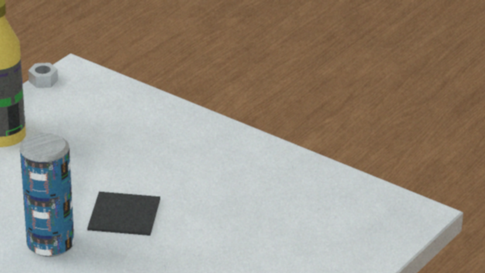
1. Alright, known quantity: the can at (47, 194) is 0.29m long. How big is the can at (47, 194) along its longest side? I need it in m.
0.29m.
